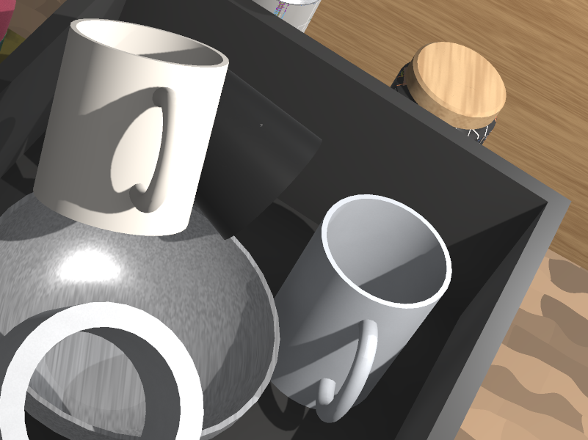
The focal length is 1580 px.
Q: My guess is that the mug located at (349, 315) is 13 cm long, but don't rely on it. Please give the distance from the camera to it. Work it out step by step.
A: Real size ≈ 12.8 cm
Edge pixels: (282, 391), (415, 212)
Apparent size = sqrt((415 - 282)^2 + (391 - 212)^2) = 223 px
Distance = focal length * real size / apparent size = 1580 * 12.8 / 223 = 90.7 cm
